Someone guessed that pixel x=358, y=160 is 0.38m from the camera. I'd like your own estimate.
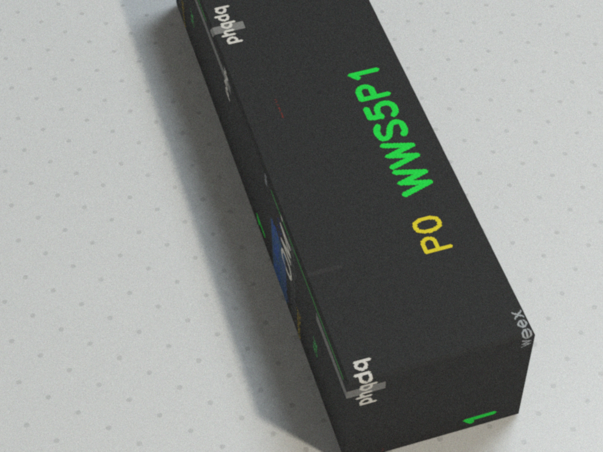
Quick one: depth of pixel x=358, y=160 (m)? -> Pixel x=358, y=160 sits about 0.379m away.
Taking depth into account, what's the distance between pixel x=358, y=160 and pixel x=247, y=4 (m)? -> ~0.071m
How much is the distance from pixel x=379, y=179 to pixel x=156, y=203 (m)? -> I get 0.082m.
